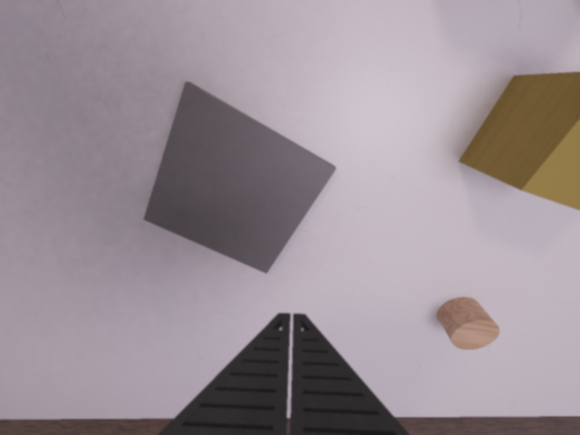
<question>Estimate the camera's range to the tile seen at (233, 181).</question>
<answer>14.3 cm</answer>
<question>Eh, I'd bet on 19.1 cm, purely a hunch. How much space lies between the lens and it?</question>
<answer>14.3 cm</answer>
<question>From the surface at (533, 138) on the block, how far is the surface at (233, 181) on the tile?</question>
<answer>14.1 cm</answer>
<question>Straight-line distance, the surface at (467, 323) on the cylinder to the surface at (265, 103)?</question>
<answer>19.6 cm</answer>
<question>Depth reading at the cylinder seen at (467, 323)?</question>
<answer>17.1 cm</answer>
